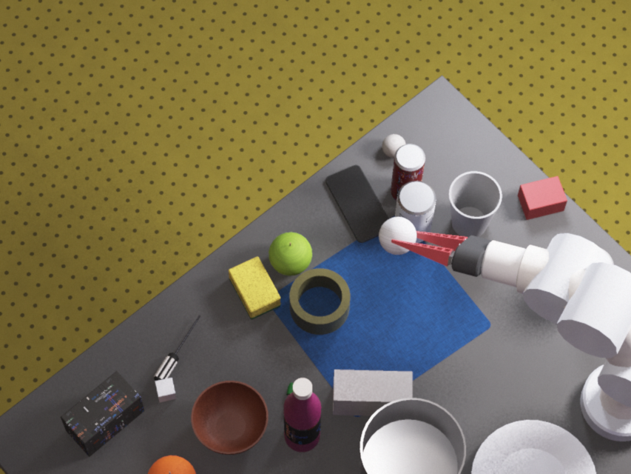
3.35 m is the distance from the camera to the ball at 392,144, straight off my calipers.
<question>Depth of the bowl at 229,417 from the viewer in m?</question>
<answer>3.14 m</answer>
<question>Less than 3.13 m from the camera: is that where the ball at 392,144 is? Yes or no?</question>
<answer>no</answer>
